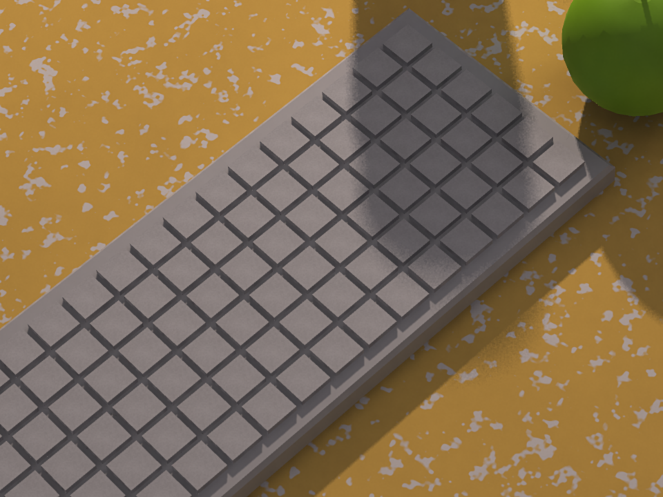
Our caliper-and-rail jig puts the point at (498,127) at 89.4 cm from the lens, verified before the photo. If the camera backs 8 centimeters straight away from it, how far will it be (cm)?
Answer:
97.4
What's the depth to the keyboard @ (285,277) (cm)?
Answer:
86.4
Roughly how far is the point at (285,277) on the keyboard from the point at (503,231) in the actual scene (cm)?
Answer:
9.2
